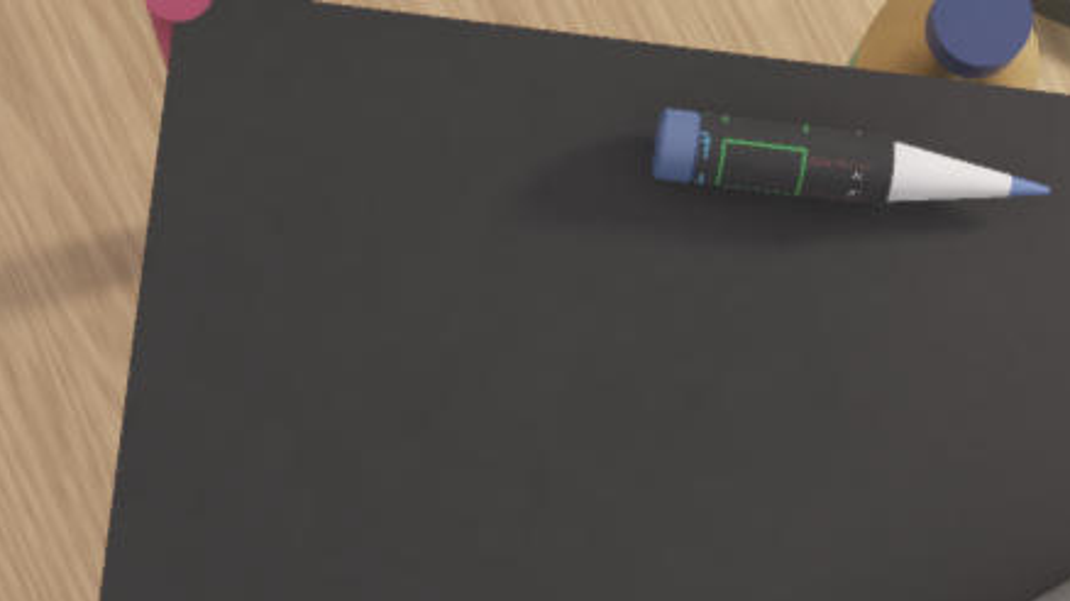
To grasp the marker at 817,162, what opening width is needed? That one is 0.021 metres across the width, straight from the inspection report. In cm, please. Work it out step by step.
True size = 2.1 cm, as given
So the width is 2.1 cm.
